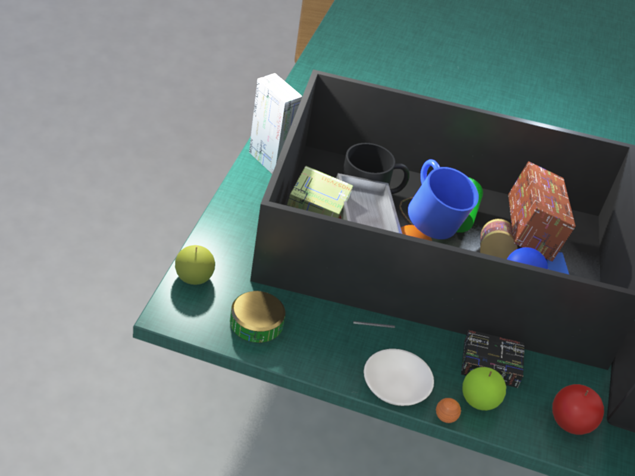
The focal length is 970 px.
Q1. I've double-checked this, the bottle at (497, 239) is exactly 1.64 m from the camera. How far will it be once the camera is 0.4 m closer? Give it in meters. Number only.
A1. 1.24

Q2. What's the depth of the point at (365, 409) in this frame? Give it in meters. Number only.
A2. 1.47

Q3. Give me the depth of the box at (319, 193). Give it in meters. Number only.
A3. 1.62

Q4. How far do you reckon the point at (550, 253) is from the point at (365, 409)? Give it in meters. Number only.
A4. 0.4

